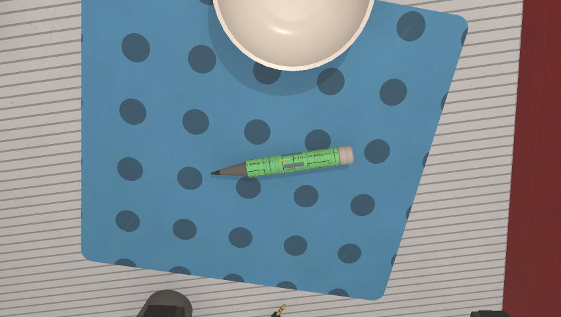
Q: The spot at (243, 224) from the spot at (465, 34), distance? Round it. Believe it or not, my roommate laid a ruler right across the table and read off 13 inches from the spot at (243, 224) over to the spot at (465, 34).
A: 13 inches
